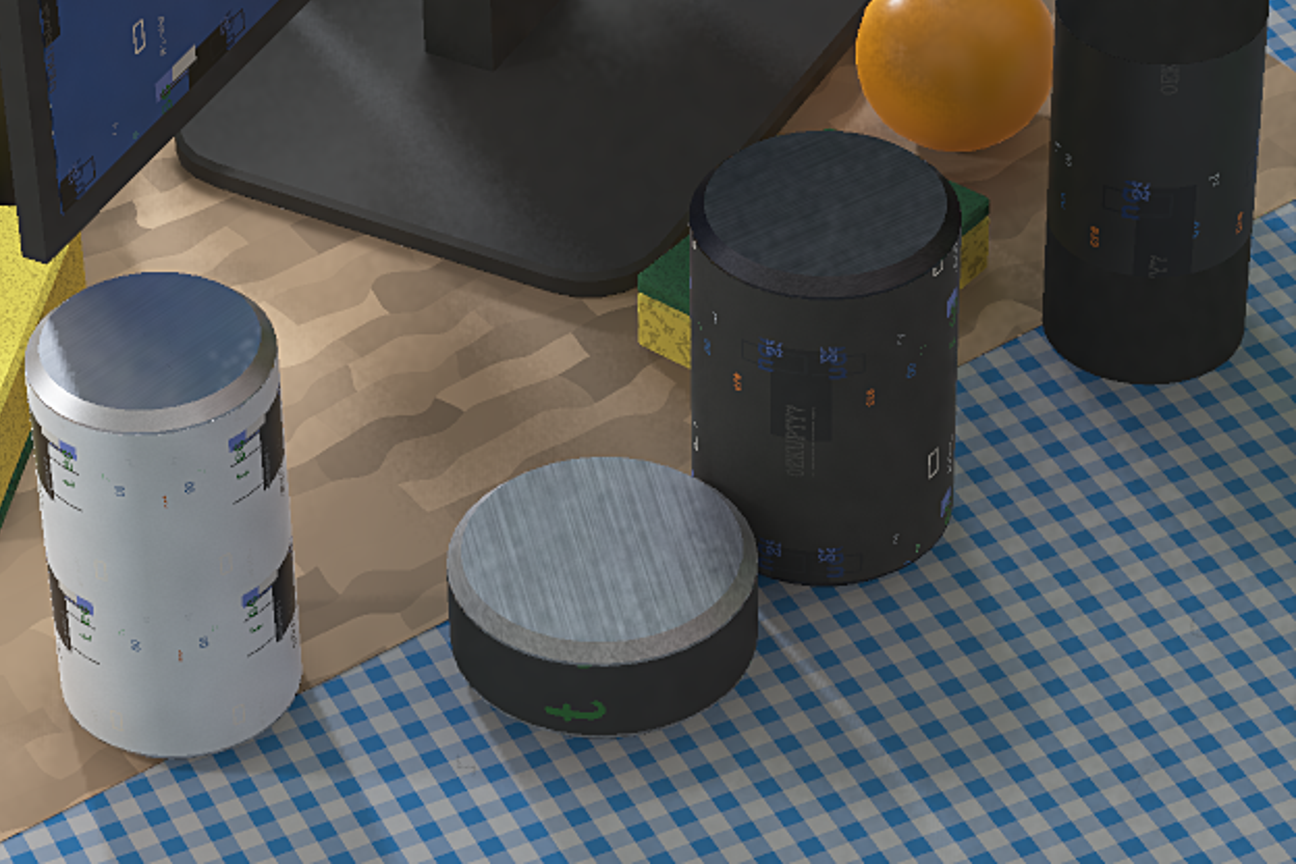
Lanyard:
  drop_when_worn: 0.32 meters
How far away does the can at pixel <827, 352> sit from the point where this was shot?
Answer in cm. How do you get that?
Physical size ~ 7.3 cm
Opposite edges: (690, 358), (956, 358)
Size in the image = 956 - 690 = 266 px
Focal length ~ 4960 px
Depth = focal length * physical size / size in the image = 4960 * 7.3 / 266 = 136.1 cm
